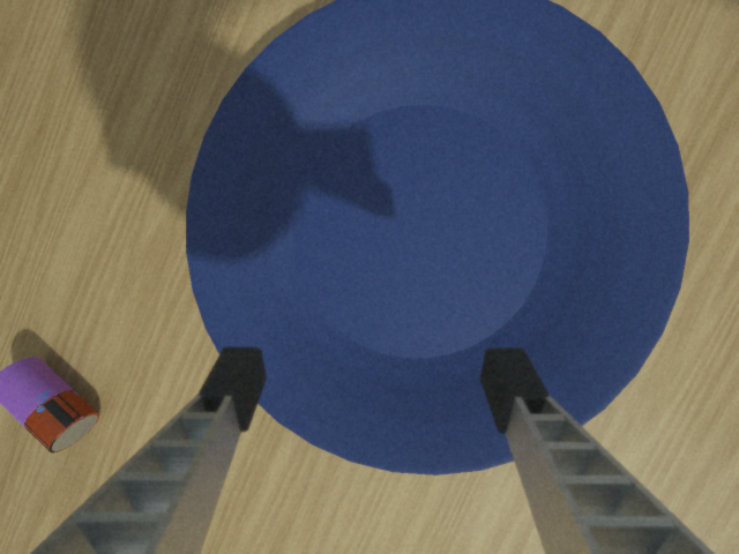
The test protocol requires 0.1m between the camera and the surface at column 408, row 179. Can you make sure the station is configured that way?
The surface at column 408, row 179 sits 0.19m from the camera.
